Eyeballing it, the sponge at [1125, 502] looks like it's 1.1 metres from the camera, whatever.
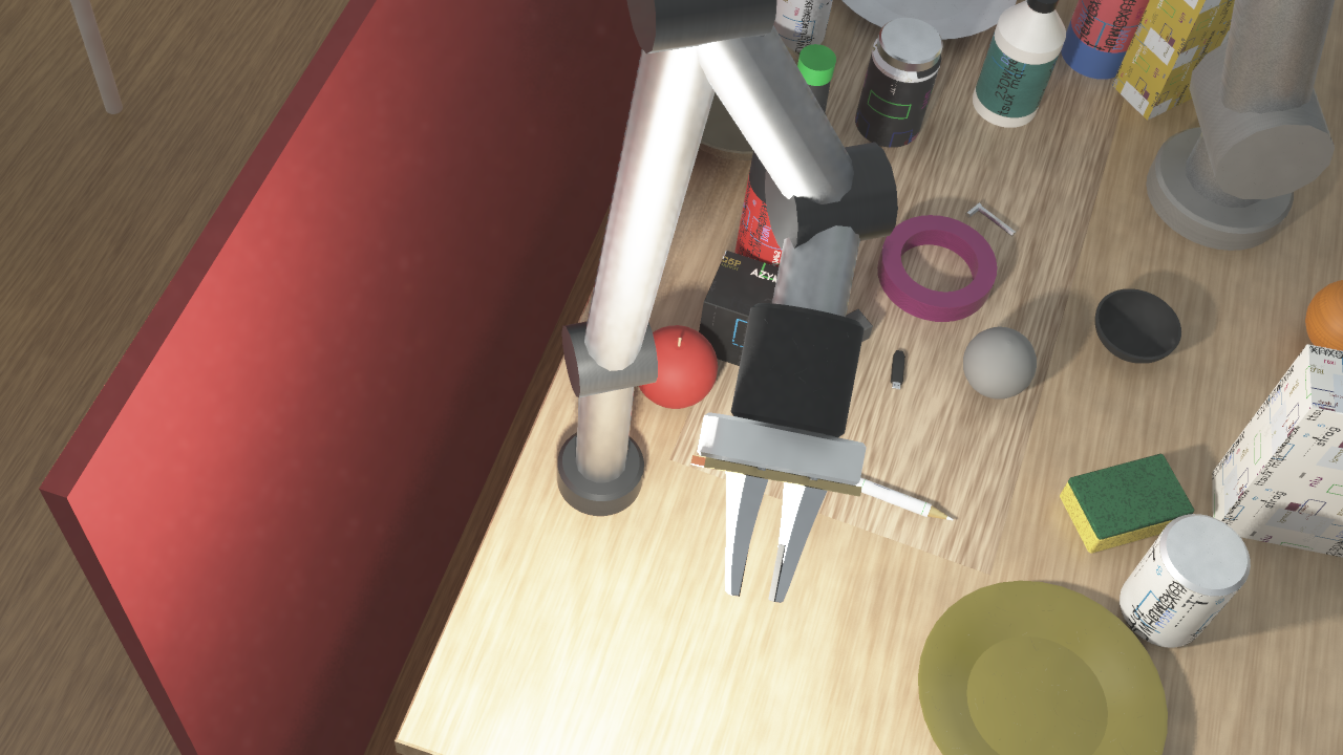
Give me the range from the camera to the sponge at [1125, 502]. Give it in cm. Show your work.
Actual span ≈ 10.1 cm
Edges: (1071, 518), (1180, 487)
Span in the image = √((1180 - 1071)² + (518 - 487)²) = 113 px
Focal length ≈ 1550 px
Depth = focal length × actual span / span in the image = 1550 × 10.1 / 113 = 138.5 cm
